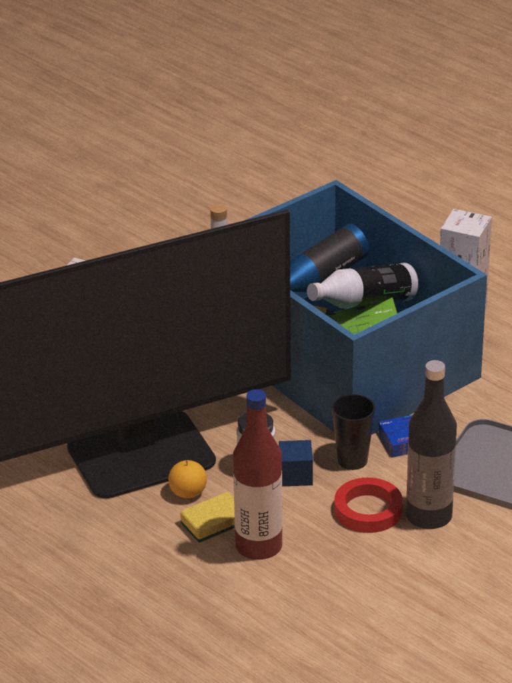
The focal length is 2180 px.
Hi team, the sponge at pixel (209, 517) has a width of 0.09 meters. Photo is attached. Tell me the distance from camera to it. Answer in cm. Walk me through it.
Actual size: about 9.0 cm, as given
Edge pixels: (186, 528), (233, 509)
Size in pixels = sqrt((233 - 186)^2 + (528 - 509)^2) = 51 px
Distance = focal length * actual size / size in pixels = 2180 * 9.0 / 51 = 384.7 cm
